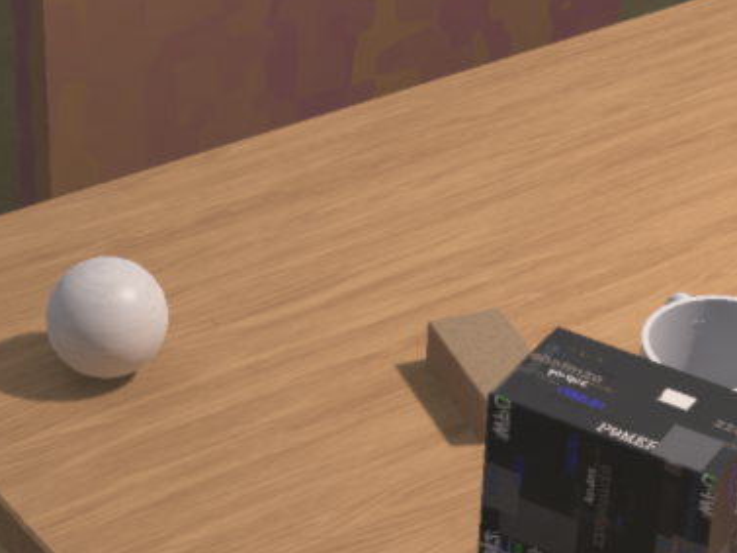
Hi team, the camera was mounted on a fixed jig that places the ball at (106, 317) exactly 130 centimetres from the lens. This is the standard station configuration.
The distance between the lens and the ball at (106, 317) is 130 centimetres.
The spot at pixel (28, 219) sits 146.9 centimetres from the camera.
